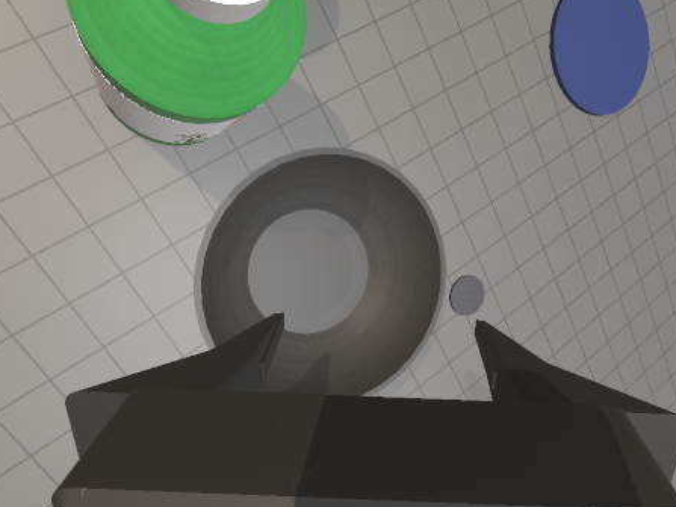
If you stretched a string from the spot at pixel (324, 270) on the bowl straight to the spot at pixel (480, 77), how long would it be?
15 cm
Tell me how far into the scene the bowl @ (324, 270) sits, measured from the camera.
27 cm
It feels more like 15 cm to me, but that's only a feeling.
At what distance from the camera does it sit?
27 cm
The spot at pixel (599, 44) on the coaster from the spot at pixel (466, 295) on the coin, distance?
19 cm
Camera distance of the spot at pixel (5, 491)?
23 cm
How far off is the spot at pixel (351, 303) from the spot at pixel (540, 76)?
19 cm
